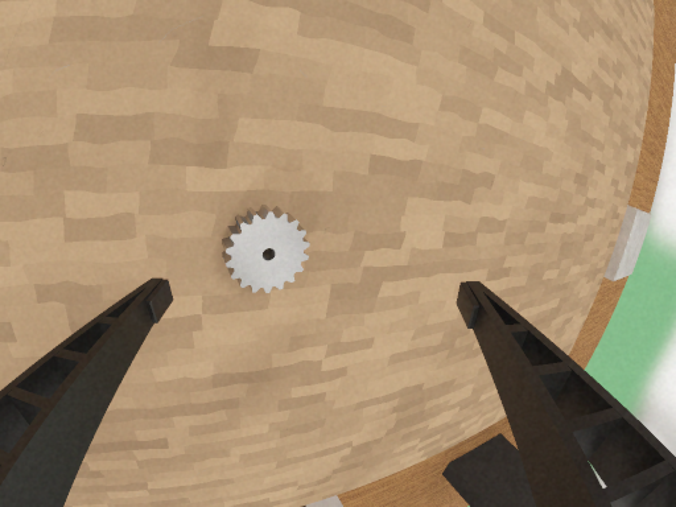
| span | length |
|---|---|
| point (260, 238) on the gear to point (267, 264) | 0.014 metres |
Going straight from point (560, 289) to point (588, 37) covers 0.287 metres.
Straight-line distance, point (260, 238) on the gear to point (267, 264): 0.014 metres.
